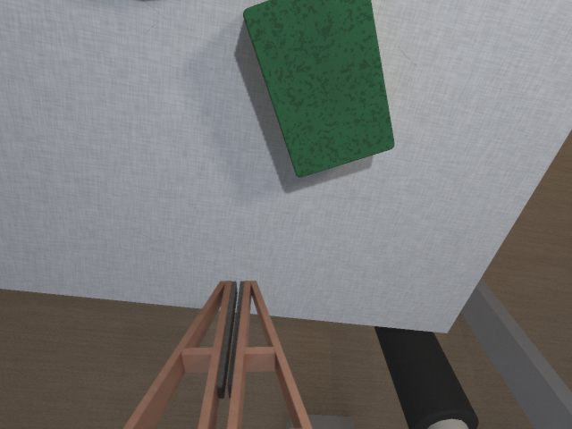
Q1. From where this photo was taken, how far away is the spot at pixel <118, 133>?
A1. 10.5 in

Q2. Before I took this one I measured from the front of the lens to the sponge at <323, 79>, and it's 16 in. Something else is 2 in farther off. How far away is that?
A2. 18 in

